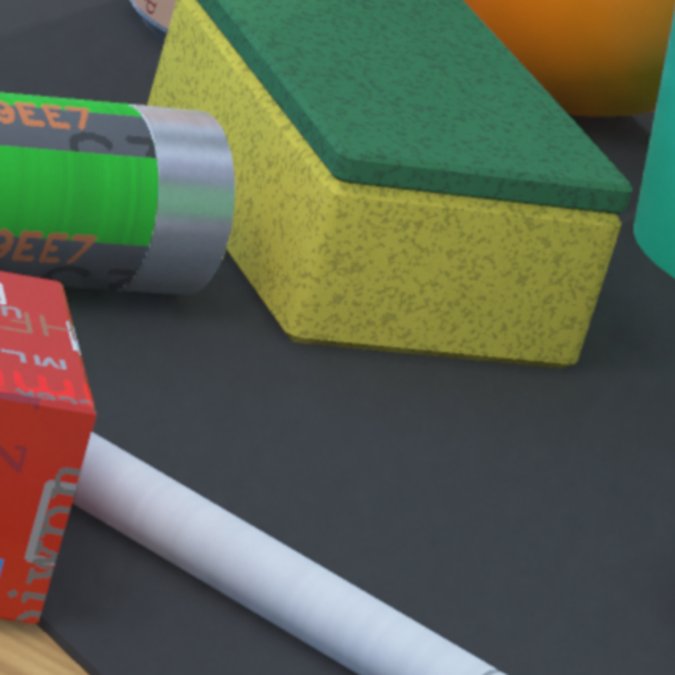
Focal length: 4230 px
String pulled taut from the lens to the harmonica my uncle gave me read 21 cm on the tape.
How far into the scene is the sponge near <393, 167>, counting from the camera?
about 74.1 cm
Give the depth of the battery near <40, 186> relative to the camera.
about 72.2 cm
